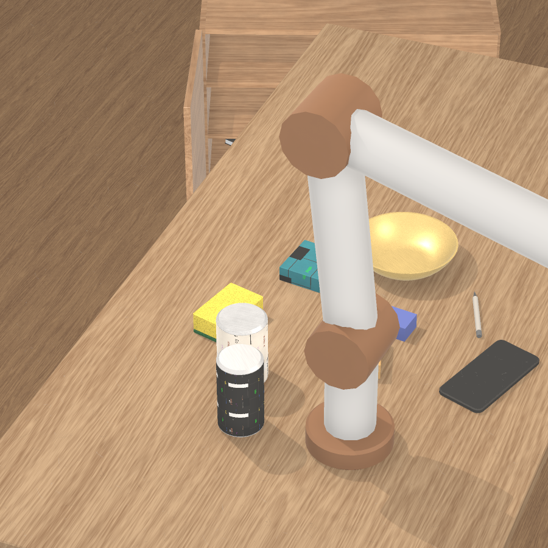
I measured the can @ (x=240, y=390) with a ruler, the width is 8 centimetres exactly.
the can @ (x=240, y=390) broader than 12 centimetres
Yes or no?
No
